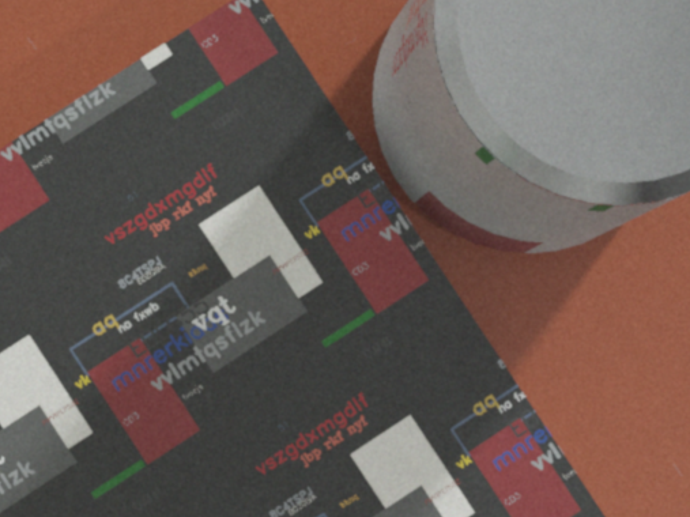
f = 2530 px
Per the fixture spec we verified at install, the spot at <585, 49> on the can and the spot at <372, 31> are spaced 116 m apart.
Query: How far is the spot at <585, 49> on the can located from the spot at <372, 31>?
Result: Roughly 116 mm. The 116 m figure must have the wrong number or unit.
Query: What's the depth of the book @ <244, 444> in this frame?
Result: ~579 mm
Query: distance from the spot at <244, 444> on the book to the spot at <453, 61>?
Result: ~118 mm
